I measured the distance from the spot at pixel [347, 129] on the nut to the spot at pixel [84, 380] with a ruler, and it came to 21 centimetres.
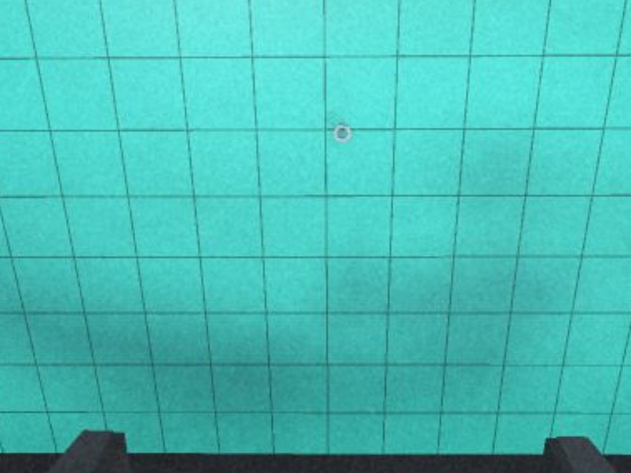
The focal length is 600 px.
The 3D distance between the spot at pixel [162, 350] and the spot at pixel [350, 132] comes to 16.2 centimetres.
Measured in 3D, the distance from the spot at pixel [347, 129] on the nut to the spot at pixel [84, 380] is 21 centimetres.
